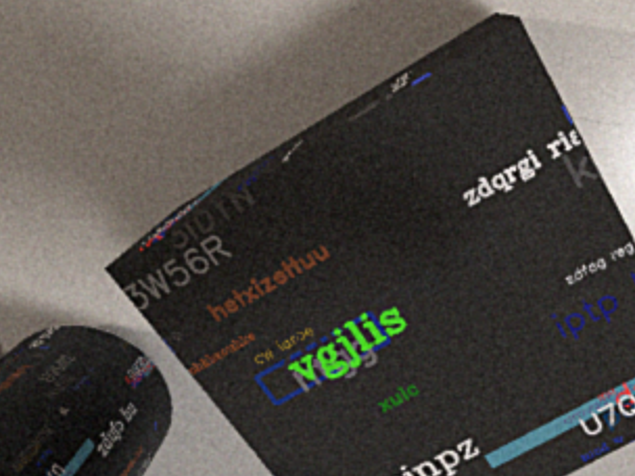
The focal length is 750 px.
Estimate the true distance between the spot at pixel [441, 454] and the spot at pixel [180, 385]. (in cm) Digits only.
10
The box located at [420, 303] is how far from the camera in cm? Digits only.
17.1
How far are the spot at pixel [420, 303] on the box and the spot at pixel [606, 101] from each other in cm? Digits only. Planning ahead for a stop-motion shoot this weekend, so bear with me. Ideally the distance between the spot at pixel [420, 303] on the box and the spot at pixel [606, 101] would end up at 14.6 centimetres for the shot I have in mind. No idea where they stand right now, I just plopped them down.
8.7
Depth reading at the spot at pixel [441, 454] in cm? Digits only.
18.2
